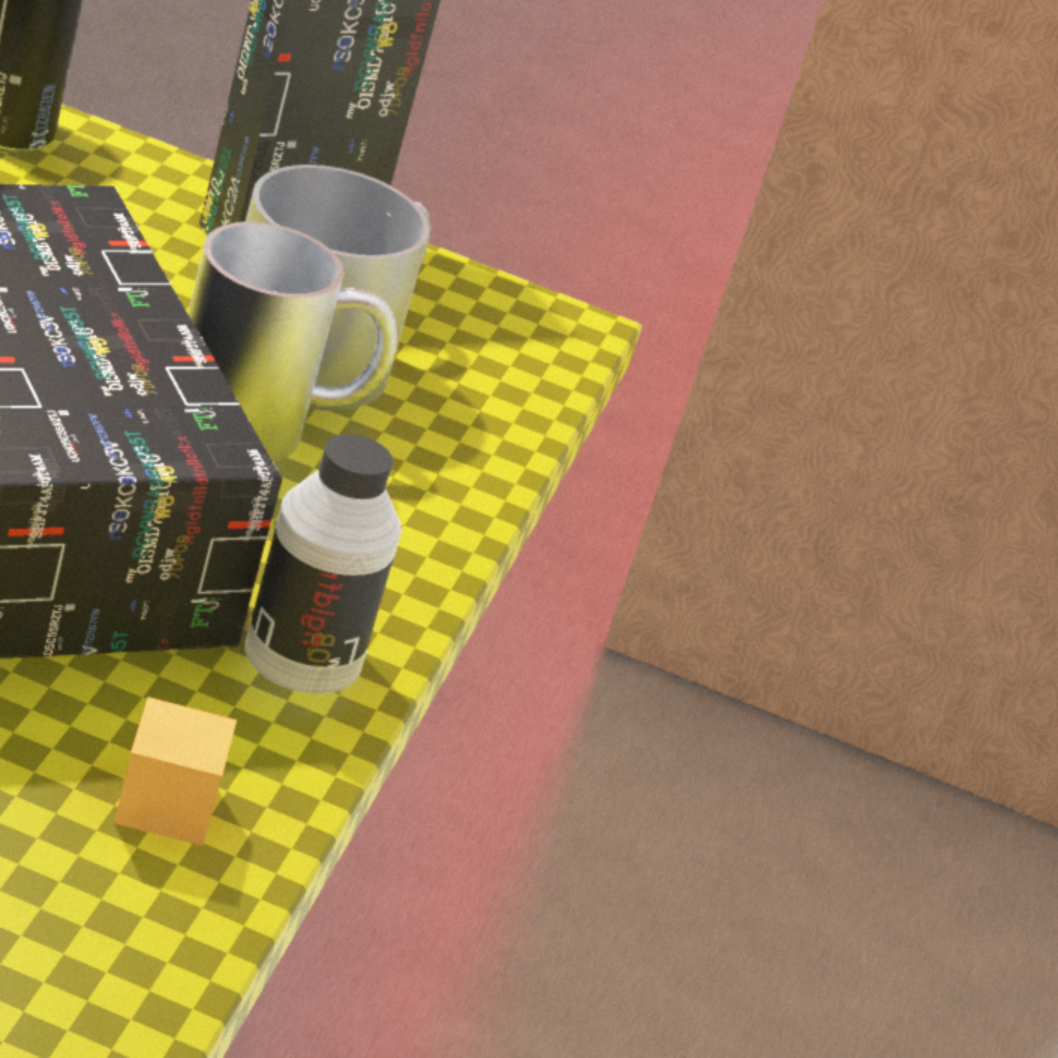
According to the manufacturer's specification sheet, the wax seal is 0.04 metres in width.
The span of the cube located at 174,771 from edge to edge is 0.04 metres.
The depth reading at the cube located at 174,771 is 1.2 metres.
